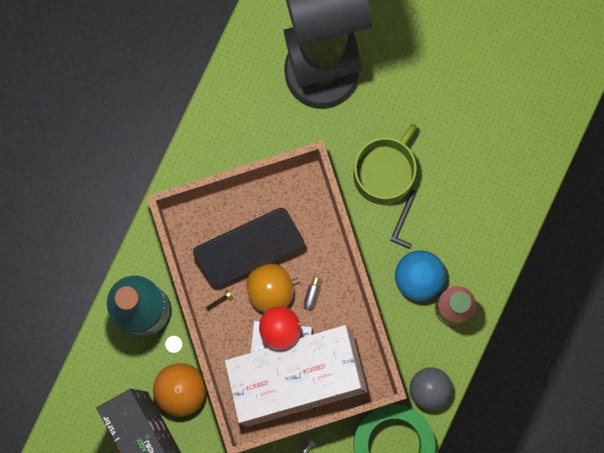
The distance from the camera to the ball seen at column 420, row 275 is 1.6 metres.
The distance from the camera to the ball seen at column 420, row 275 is 1.6 metres.
